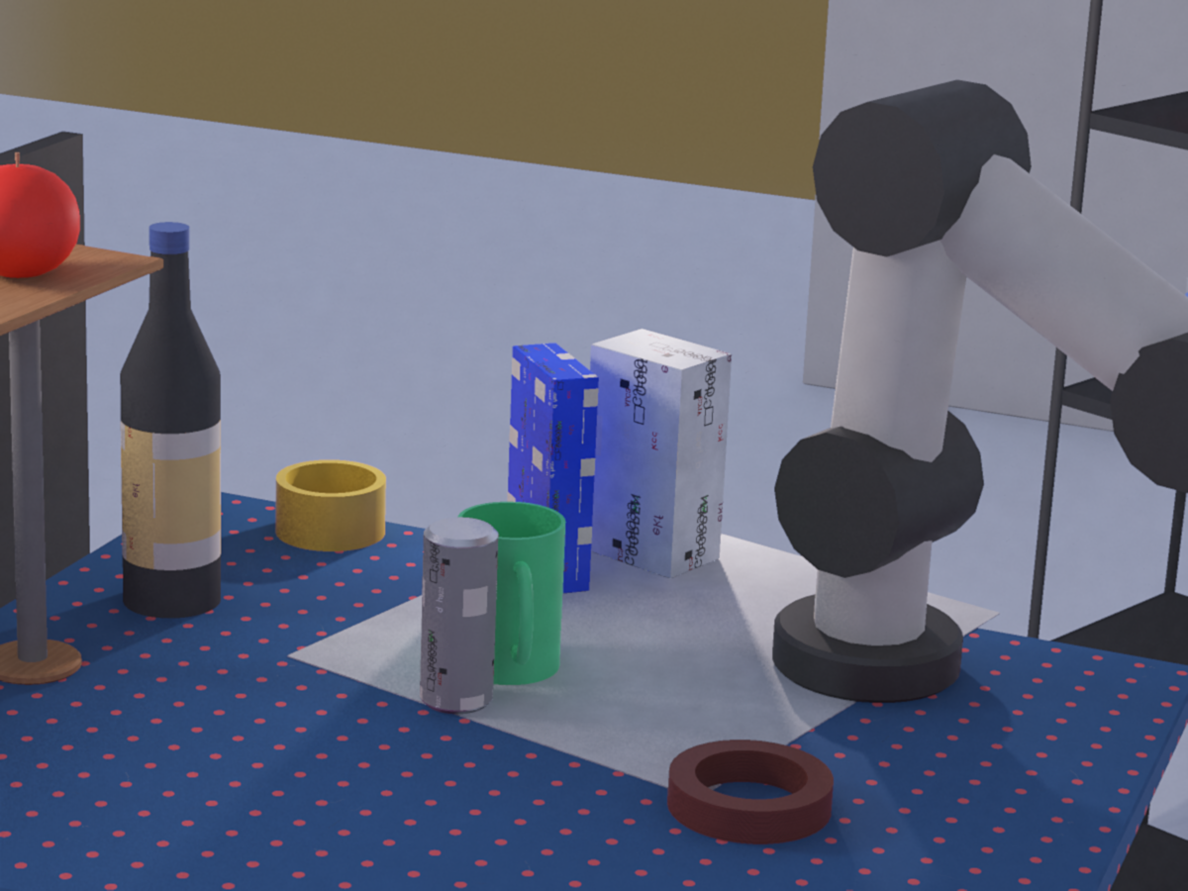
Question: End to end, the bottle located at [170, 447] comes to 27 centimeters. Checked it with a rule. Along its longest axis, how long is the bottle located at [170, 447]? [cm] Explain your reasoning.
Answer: Physical size = 27.0 cm (as stated)
No estimate is needed, so the answer is 27.0 cm.
